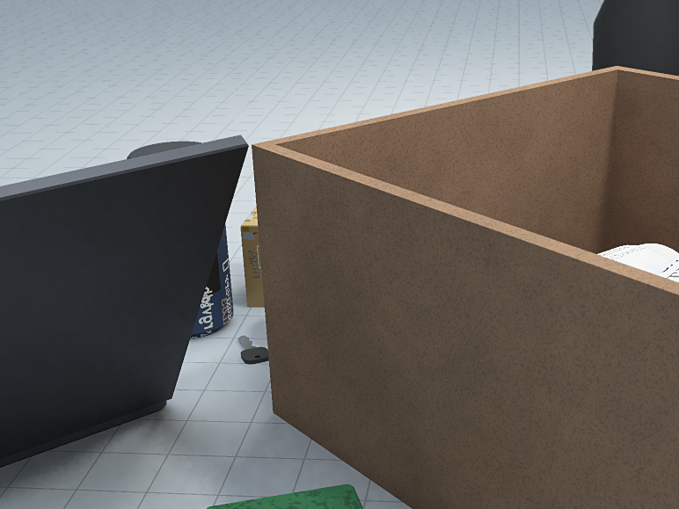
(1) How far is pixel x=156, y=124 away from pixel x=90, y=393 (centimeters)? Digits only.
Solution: 83
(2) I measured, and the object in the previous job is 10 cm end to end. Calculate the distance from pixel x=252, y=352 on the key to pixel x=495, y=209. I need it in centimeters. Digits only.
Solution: 19.1
